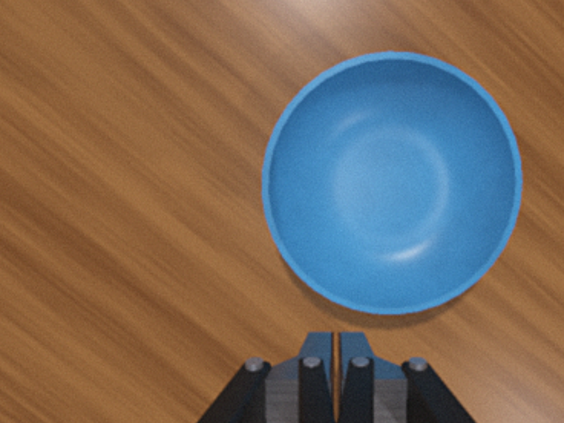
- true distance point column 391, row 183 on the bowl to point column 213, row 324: 5 in.
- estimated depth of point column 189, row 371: 8 in.
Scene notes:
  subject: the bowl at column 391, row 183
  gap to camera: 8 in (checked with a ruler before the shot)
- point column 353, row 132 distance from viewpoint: 8 in.
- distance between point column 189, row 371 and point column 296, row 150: 6 in.
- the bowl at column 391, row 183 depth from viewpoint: 8 in.
